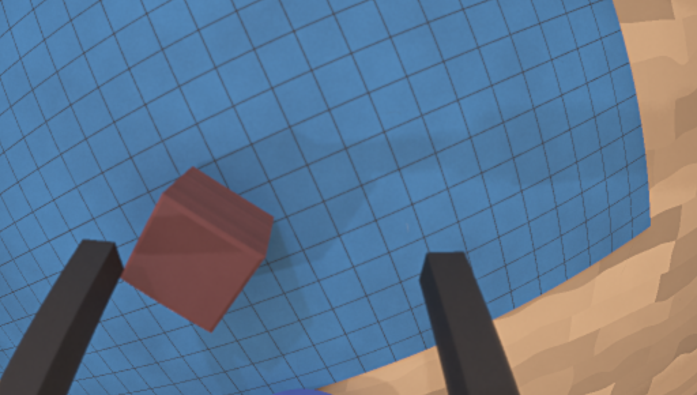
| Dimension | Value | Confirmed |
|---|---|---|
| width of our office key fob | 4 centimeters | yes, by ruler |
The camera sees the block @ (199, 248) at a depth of 11 centimeters.
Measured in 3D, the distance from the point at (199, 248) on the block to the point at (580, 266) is 17 centimeters.
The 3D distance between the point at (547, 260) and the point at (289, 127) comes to 13 centimeters.
